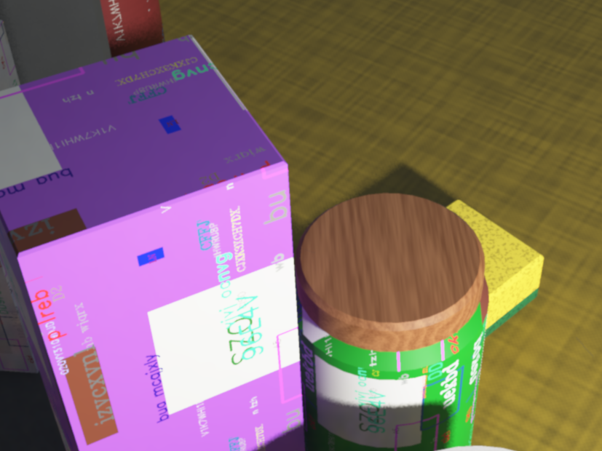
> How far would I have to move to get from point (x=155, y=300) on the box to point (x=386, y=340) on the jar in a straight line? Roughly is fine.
0.09 metres
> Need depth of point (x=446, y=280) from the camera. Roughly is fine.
0.38 metres
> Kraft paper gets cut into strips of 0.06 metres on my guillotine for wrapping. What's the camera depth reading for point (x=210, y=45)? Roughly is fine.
0.71 metres
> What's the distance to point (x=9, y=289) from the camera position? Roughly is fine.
0.47 metres
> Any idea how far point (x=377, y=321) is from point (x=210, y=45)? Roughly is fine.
0.38 metres
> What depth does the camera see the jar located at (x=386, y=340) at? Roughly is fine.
0.37 metres
